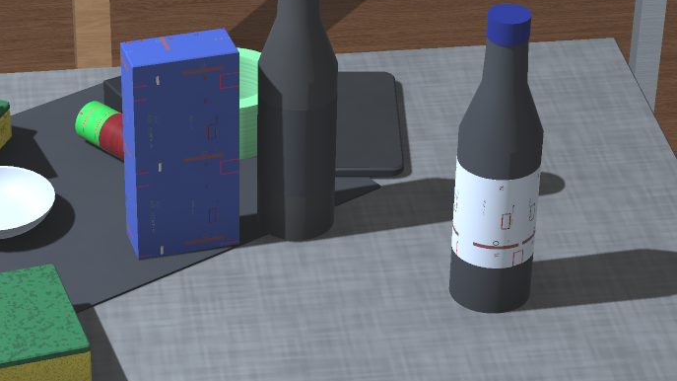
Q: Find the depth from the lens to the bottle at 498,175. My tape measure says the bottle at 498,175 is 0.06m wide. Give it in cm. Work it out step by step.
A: Actual size ≈ 6.0 cm, as given
Edges: (457, 156), (540, 161)
Size in the image = √((540 − 457)² + (161 − 156)²) = 83 px
Focal length ≈ 2280 px
Depth = focal length × actual size / size in the image = 2280 × 6.0 / 83 = 164.8 cm
